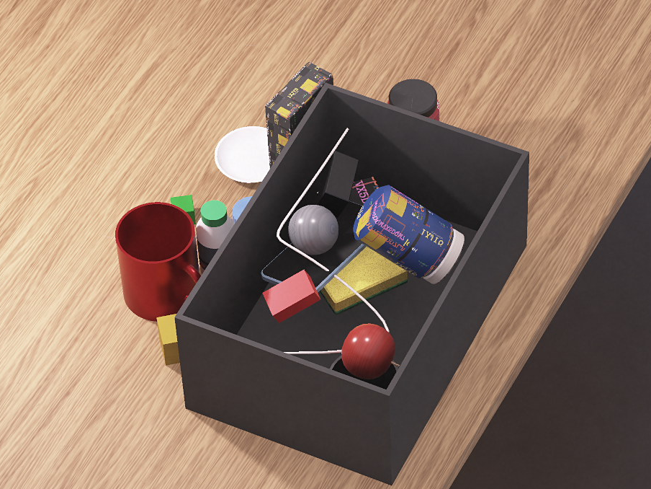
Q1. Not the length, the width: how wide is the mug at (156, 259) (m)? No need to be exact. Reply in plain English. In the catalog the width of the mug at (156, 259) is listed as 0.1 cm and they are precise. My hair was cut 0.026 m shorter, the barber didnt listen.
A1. I think there's been a mix-up: it looks like 0.1 m, not 0.1 cm.

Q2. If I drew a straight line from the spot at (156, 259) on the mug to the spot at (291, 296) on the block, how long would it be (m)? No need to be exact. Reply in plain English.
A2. I get 0.3 m.

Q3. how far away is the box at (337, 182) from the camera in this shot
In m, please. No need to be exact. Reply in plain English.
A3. It's about 3.5 m away.

